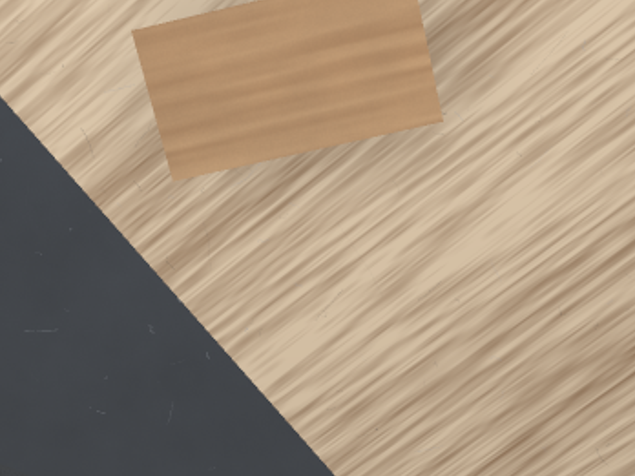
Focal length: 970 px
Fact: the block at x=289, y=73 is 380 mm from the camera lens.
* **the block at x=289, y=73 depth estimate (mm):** 380
